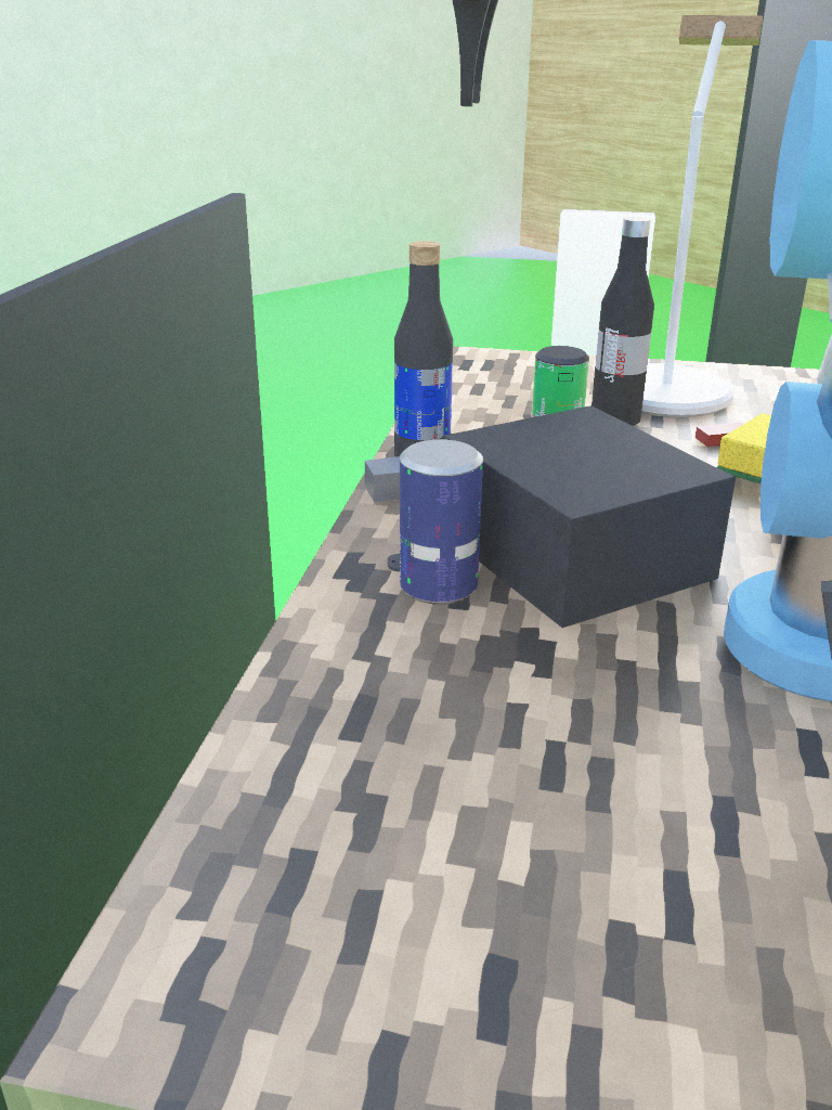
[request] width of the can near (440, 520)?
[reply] about 6.4 centimeters
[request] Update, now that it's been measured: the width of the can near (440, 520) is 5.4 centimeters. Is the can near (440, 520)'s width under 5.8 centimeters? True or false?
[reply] true
